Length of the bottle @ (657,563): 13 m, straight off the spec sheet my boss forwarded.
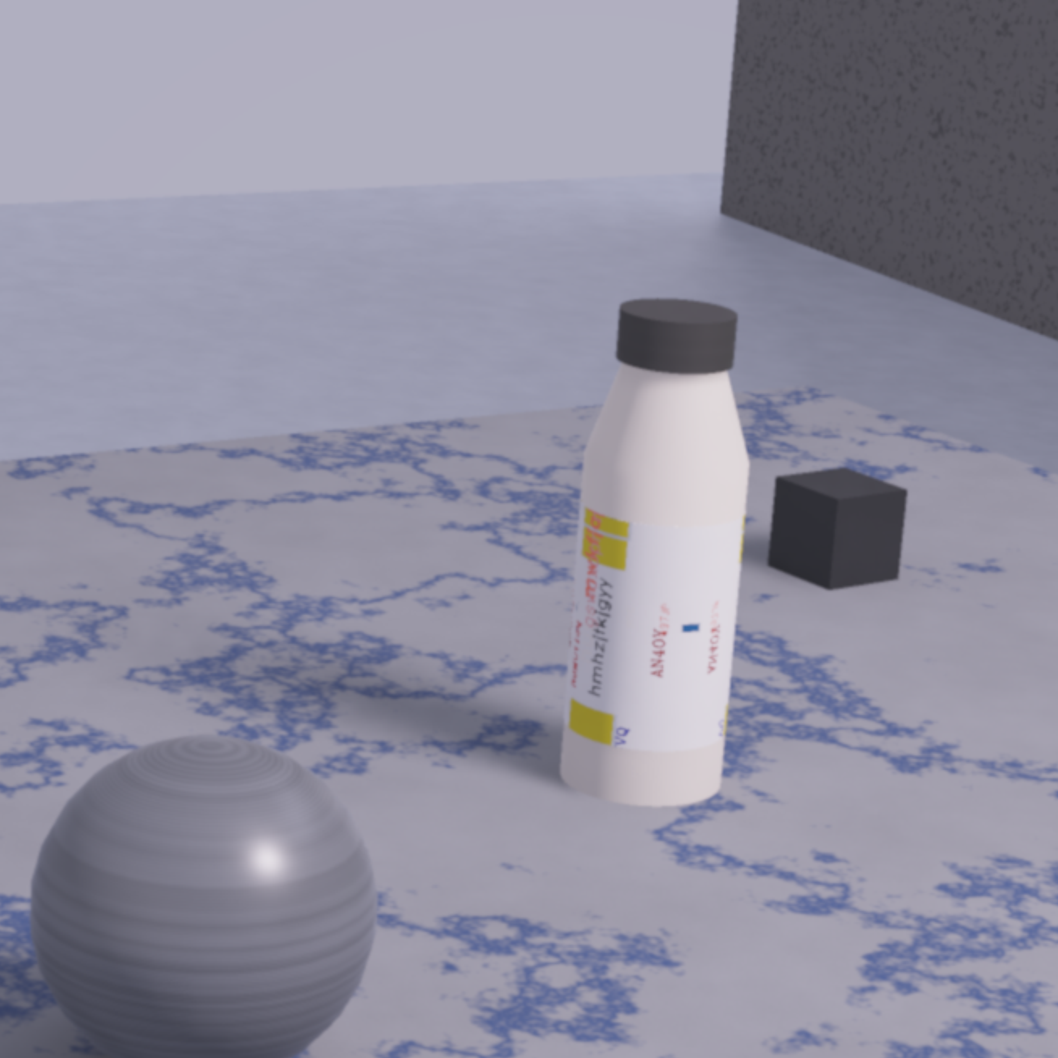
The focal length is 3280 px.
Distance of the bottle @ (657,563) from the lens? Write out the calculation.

13 m can't be right, so I'll go by the picture.
True size ≈ 13.0 cm
Endpoints: (637, 805), (679, 300)
Apparent size = sqrt((679 - 637)^2 + (805 - 300)^2) = 507 px
Distance from the camera = focal length * true size / apparent size = 3280 * 13.0 / 507 = 84.1 cm
